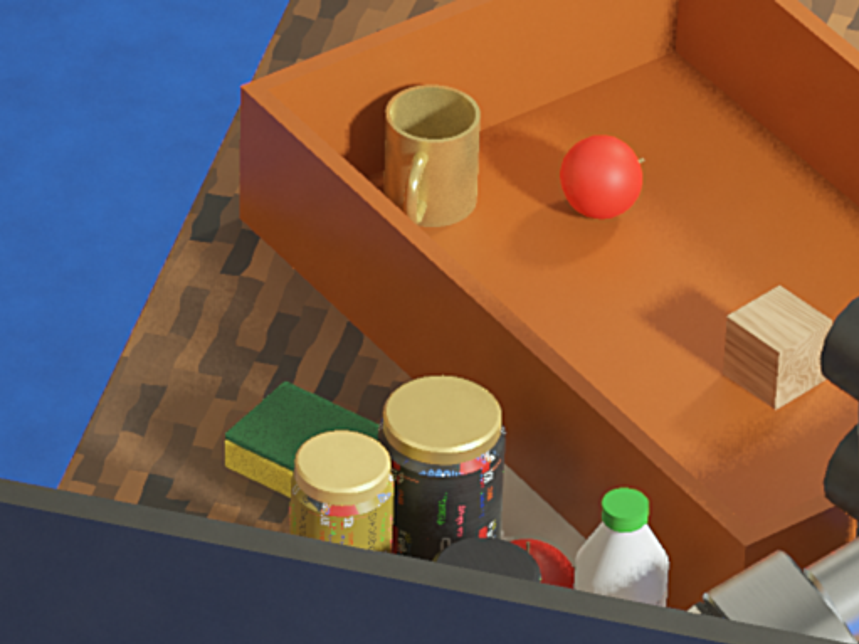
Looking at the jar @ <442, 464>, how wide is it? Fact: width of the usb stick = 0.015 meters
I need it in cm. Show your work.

Distance from the camera ≈ 451.0 cm
Endpoints: (391, 473), (503, 460)
Size in the image = √((503 - 391)² + (473 - 460)²) = 113 px
Focal length ≈ 6680 px
Physical size = distance from the camera × size in the image / focal length = 451.0 × 113 / 6680 = 7.6 cm
